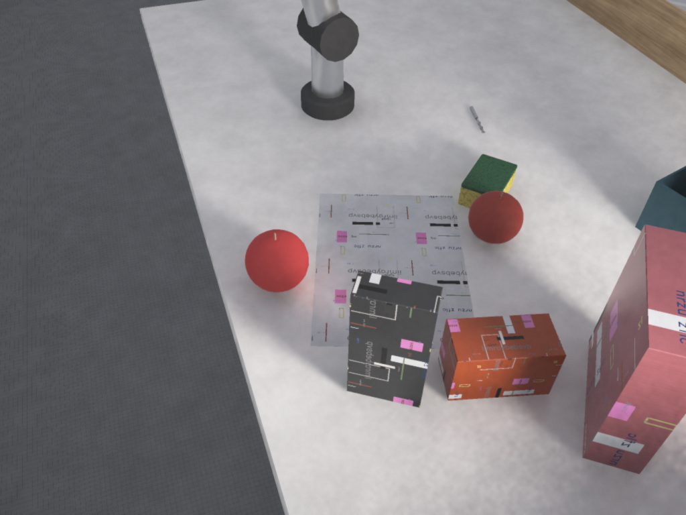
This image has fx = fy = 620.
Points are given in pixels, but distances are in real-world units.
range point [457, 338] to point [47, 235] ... 1549 millimeters.
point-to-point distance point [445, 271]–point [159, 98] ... 1871 millimeters.
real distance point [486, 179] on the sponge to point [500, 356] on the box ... 360 millimeters.
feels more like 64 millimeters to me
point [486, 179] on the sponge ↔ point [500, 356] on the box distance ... 360 millimeters.
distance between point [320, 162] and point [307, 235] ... 177 millimeters.
